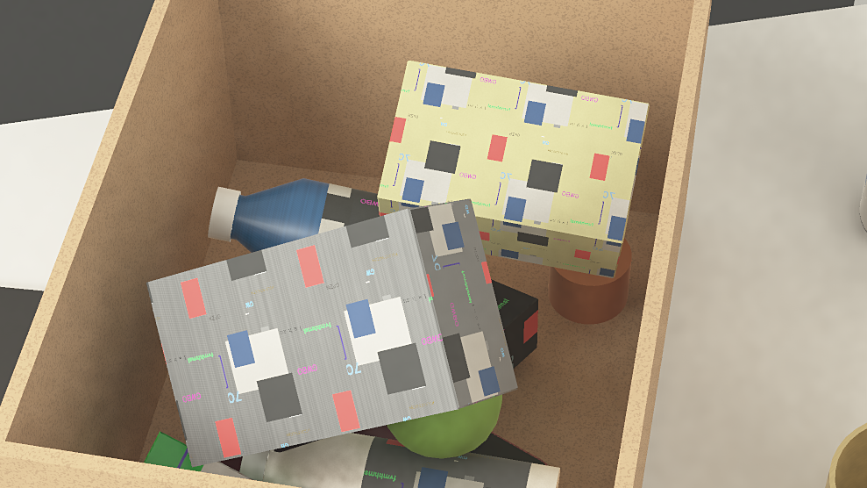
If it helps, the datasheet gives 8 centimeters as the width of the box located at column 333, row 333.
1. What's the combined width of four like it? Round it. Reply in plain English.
Going by the figure you gave, it's 32 centimeters.
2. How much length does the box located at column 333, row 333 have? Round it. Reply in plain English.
Along its longest axis, the box located at column 333, row 333 measures 14 centimeters.
